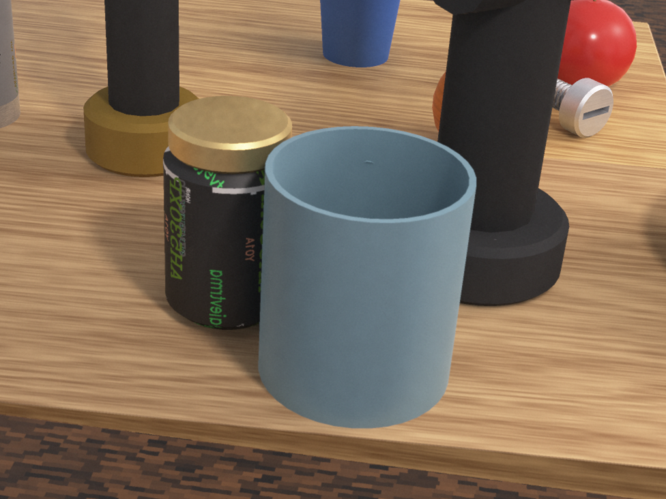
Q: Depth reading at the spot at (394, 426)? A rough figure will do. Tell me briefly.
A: Maybe 20 in.
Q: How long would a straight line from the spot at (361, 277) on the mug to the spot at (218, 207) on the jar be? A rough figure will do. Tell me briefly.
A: About 4 in apart.
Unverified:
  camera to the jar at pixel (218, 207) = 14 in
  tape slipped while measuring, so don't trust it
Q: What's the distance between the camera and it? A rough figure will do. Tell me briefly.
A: Roughly 20 in from the viewpoint.
